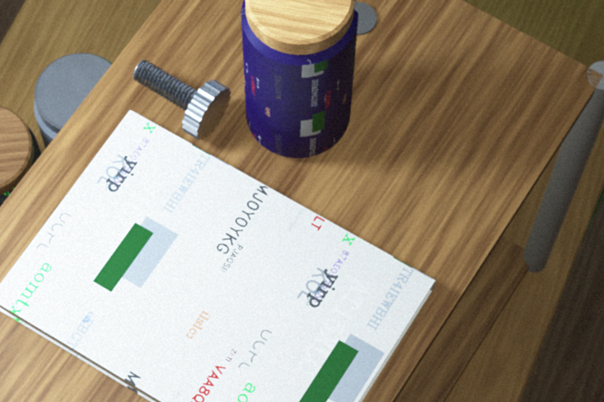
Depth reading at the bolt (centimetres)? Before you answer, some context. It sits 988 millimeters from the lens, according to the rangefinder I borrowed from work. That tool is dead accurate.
98.8 centimeters

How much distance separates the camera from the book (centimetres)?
94.7 centimeters

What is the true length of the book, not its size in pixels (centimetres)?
22.7 centimeters

